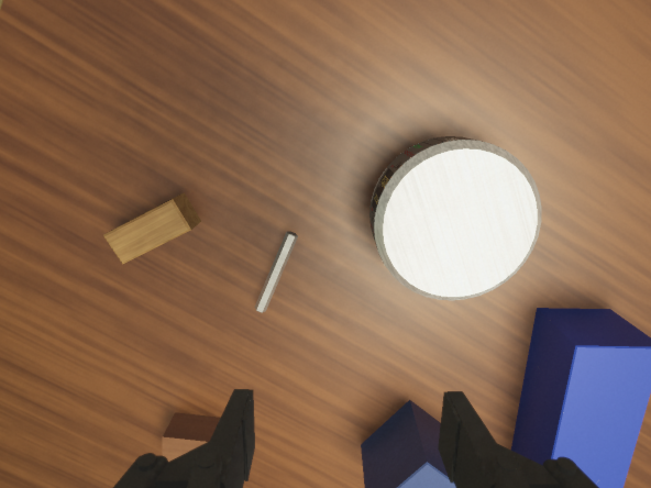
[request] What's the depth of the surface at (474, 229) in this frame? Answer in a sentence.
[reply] It's 8.4 inches away.
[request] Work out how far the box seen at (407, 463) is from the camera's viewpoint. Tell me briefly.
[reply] Maybe 9.7 inches.
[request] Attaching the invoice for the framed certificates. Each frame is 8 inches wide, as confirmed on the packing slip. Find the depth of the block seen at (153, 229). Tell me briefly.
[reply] Estimated at 9.1 inches.
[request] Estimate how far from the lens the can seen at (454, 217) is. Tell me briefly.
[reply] About 8.4 inches from the camera.
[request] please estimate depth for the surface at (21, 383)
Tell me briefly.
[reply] Close to 11.3 inches.
